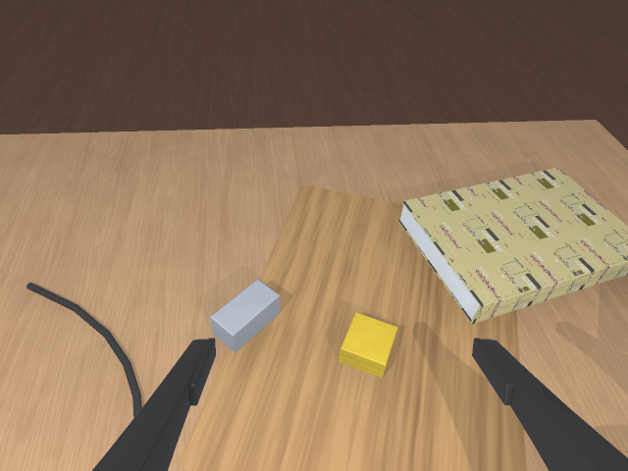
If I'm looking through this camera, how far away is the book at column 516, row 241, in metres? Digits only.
0.443
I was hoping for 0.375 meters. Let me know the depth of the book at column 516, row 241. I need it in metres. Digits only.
0.443
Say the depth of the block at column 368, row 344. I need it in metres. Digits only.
0.362
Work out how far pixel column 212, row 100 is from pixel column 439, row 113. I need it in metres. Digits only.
1.232
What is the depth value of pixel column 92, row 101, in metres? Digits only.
2.423
